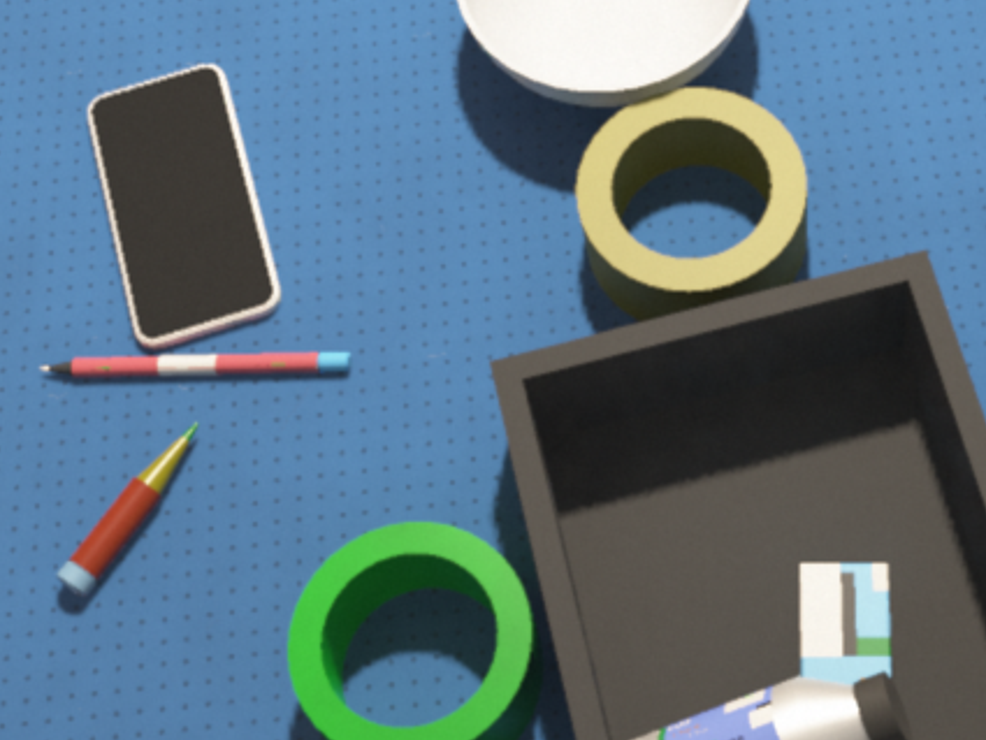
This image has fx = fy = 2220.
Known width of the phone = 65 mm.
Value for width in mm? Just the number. 65
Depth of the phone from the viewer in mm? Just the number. 999
